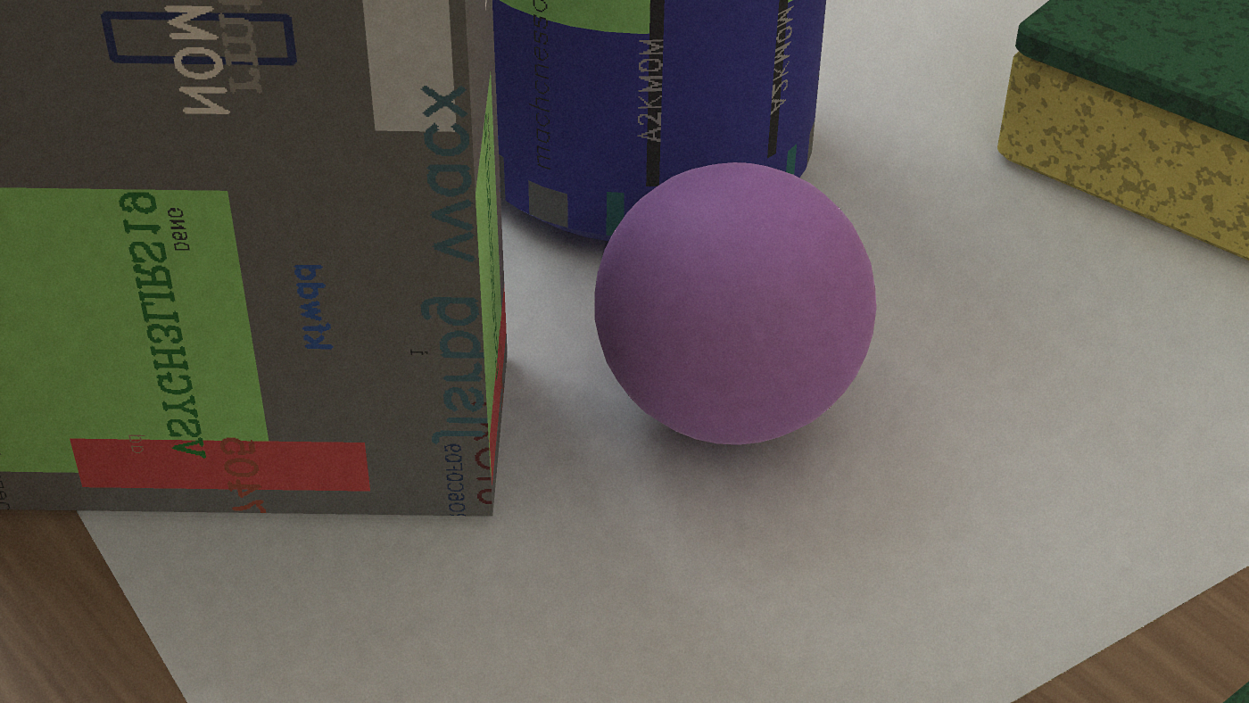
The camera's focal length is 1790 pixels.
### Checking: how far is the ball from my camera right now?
26.7 centimeters

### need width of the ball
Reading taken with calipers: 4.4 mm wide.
I think there's been a mix-up: it looks like 4.4 centimeters, not 4.4 mm.

